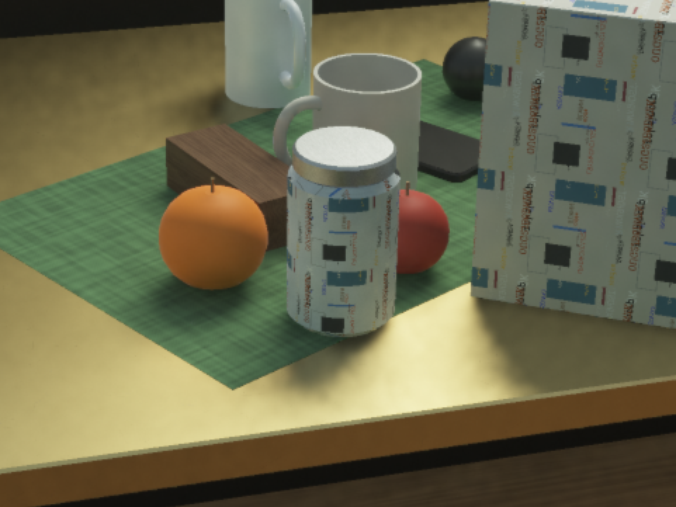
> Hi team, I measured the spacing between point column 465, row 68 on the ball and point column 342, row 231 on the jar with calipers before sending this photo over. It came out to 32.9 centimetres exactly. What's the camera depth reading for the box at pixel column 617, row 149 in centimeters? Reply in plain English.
94.1 centimetres from the camera.
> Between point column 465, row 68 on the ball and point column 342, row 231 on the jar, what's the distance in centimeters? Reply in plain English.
You said it's 32.9 centimetres.
